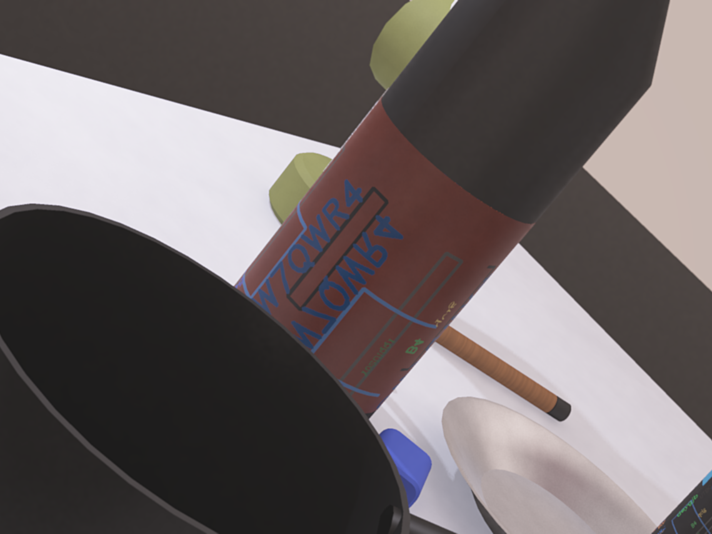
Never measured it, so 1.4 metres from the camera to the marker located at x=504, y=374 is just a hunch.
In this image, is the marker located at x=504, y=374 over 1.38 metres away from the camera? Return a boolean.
False

